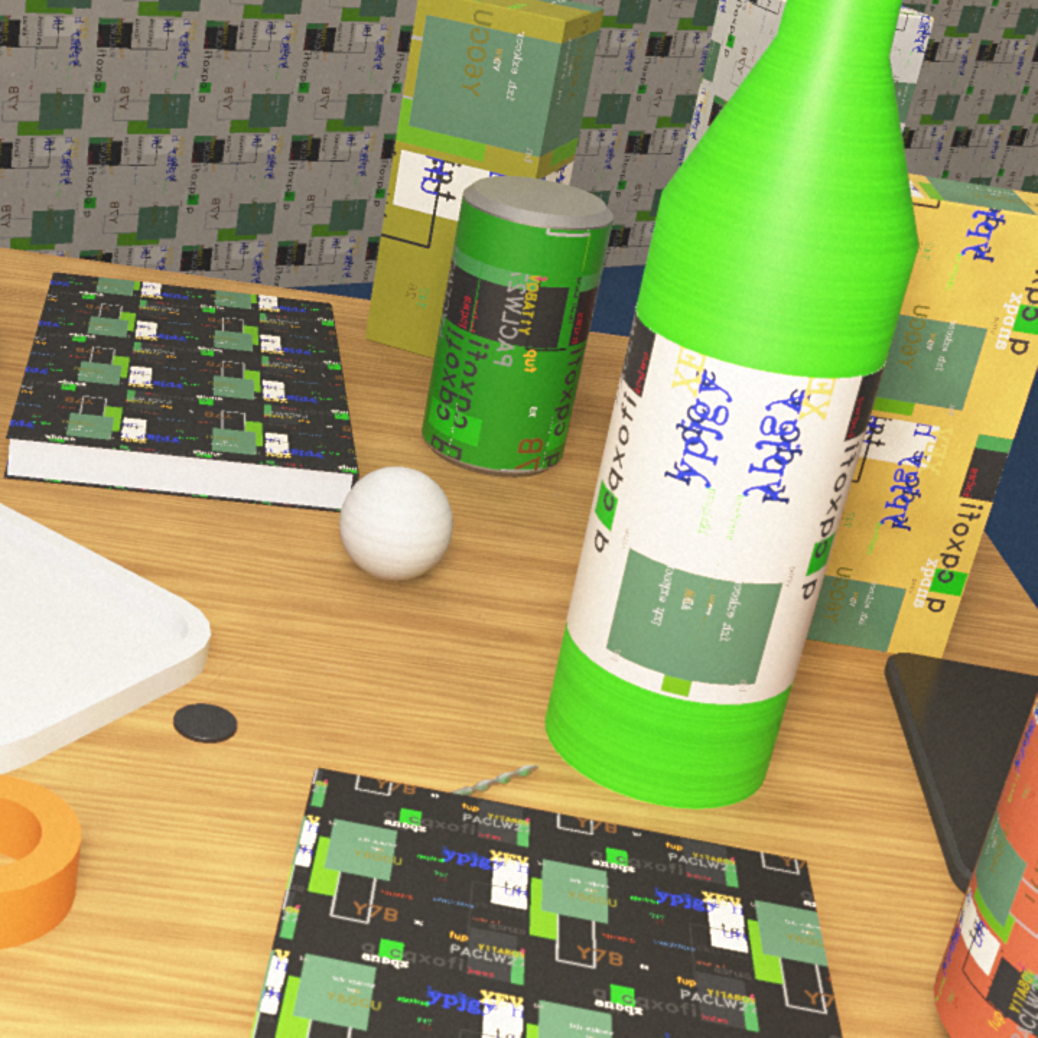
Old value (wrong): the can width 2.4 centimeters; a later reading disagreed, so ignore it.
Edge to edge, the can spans 6.4 centimeters.
